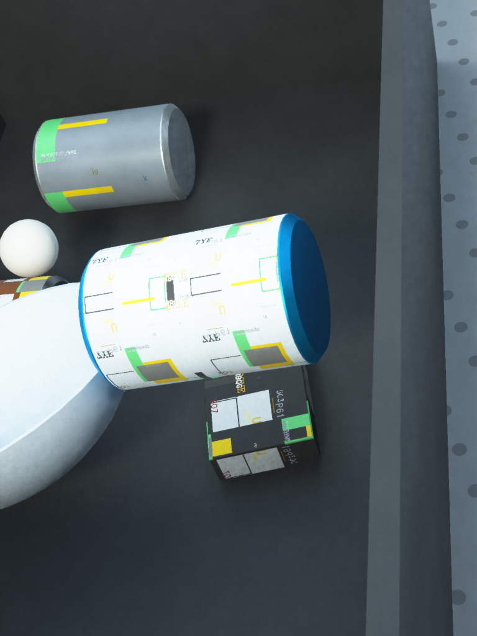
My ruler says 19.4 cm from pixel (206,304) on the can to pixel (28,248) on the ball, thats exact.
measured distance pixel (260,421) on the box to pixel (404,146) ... 17.4 cm
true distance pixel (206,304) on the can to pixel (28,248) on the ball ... 19.4 cm
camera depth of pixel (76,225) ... 65.5 cm
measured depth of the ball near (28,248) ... 54.1 cm
